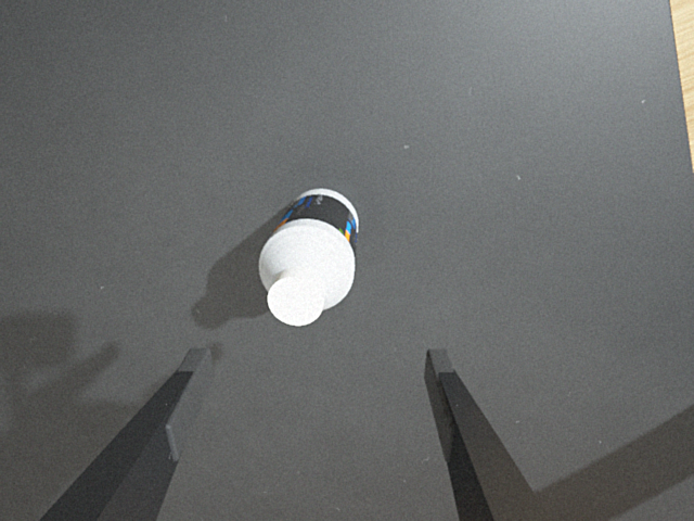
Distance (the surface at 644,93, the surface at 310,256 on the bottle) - 26 centimeters
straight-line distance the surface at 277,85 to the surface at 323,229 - 12 centimeters
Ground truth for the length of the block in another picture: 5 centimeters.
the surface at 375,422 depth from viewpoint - 42 centimeters
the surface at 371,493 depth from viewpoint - 47 centimeters
